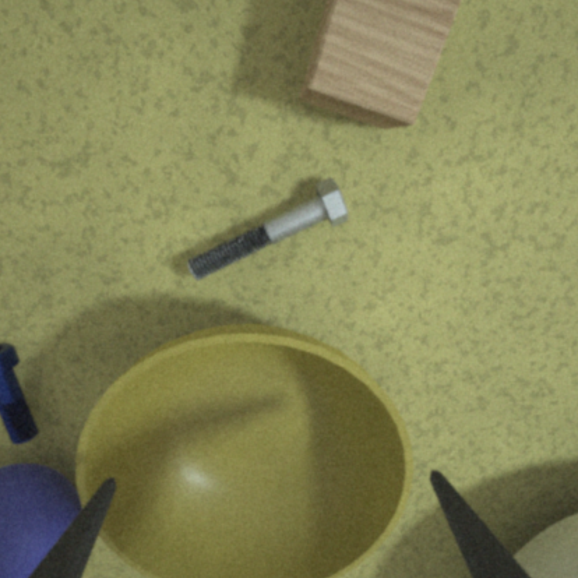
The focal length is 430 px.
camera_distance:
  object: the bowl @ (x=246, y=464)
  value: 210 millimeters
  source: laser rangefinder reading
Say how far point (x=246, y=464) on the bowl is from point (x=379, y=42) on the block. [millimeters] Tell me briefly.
Straight line: 182 millimeters.
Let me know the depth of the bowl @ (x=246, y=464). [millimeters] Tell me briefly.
According to the information above, 210 millimeters.
